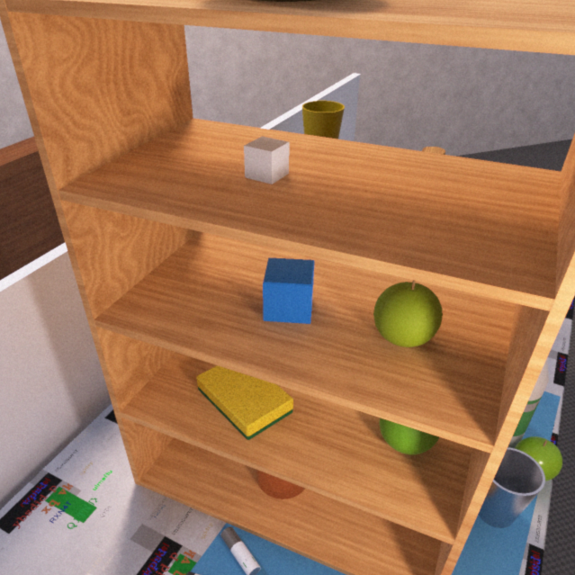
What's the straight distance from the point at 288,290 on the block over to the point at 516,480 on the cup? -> Looks like 426 mm.
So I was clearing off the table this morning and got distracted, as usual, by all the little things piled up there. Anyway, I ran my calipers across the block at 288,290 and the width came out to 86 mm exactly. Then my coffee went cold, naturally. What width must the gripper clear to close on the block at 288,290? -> It's 86 mm.
